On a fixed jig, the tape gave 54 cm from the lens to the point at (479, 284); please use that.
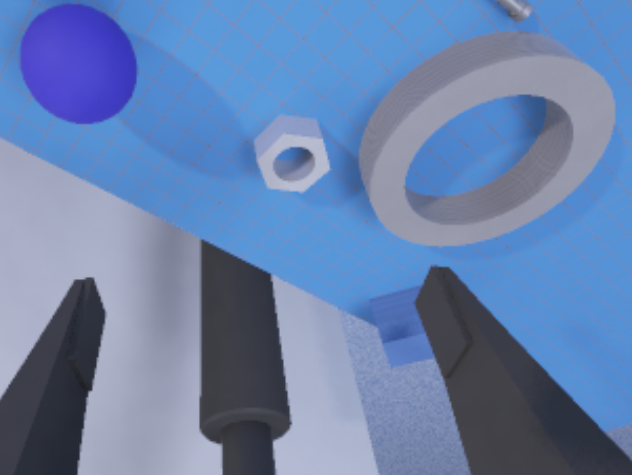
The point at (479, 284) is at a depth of 54 cm.
